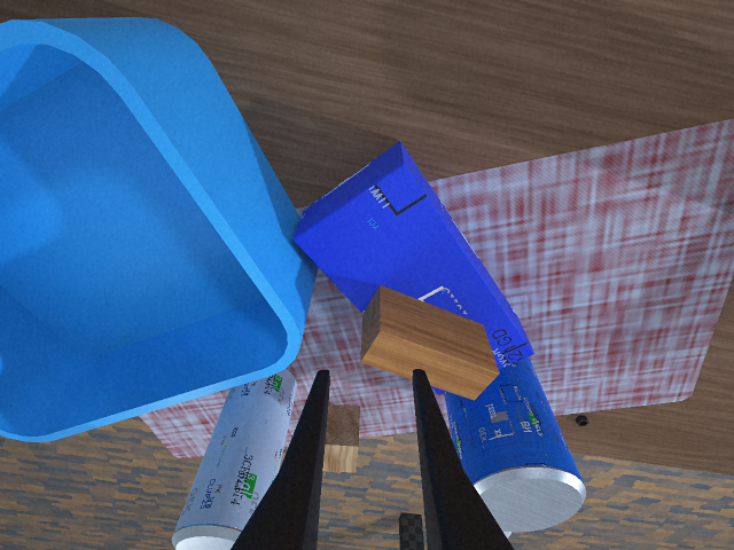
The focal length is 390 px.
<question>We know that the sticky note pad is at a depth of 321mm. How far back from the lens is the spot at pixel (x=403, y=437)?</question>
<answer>The depth is 1469mm.</answer>
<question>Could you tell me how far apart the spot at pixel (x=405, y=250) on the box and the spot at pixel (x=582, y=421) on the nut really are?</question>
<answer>approx 267mm</answer>
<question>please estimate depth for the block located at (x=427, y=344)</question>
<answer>209mm or so.</answer>
